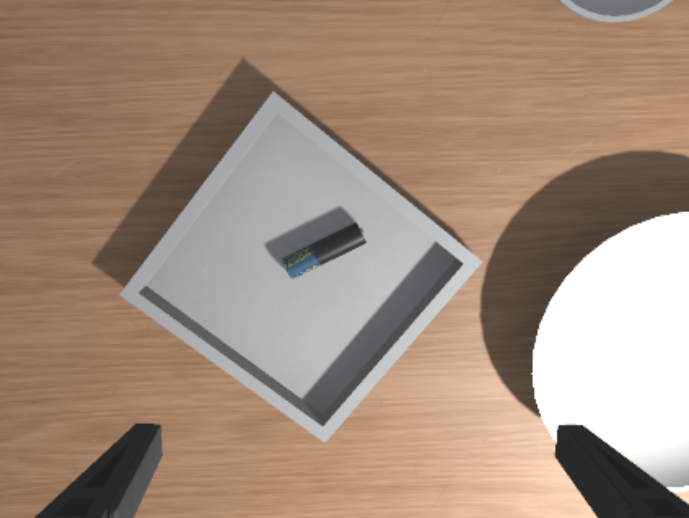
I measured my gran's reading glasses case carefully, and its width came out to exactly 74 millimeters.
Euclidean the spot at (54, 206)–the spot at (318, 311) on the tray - 173 millimeters
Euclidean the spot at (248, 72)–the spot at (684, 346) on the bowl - 322 millimeters
